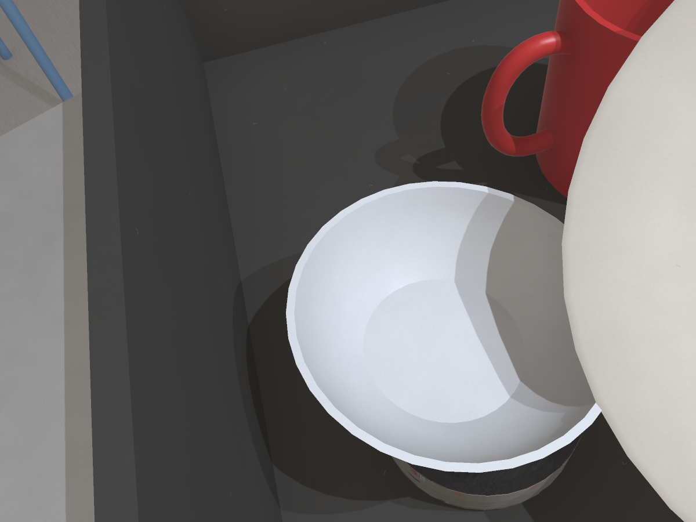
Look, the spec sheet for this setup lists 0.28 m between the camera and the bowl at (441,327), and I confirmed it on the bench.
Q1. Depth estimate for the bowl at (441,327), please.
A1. 0.28 m

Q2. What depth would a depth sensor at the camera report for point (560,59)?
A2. Around 0.304 m

